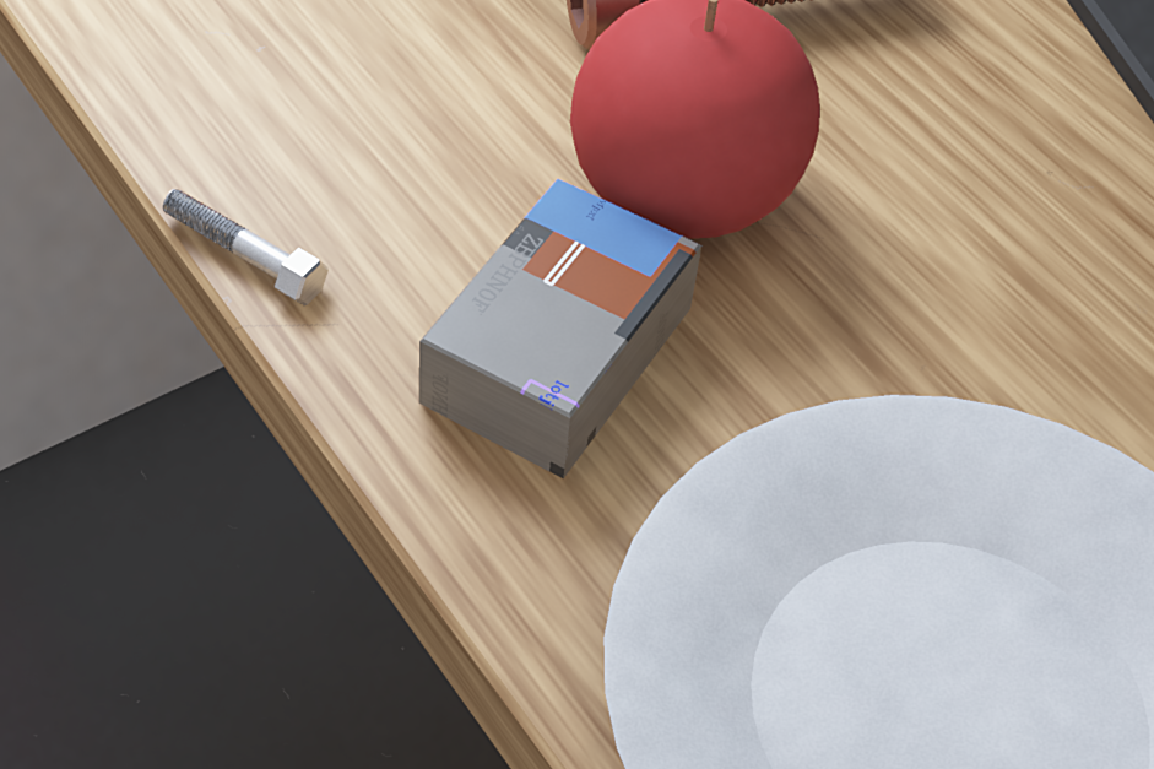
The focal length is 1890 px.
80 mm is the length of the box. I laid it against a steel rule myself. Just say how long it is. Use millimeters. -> 80 mm
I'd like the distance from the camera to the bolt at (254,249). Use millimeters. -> 570 mm
